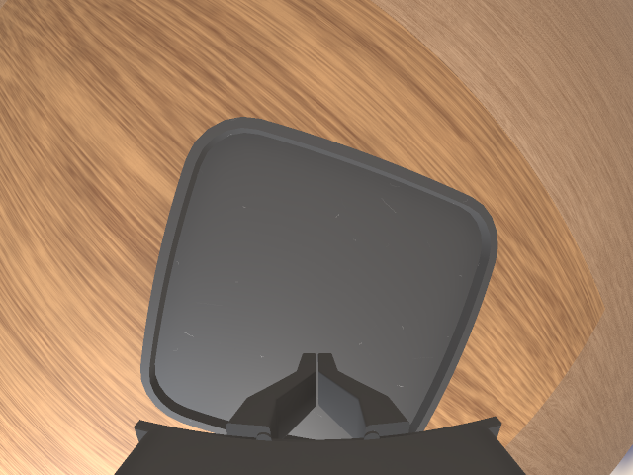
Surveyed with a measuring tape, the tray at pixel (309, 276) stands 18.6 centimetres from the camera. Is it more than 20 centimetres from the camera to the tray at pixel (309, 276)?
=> Nope.
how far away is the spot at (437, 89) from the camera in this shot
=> 18.9 centimetres.
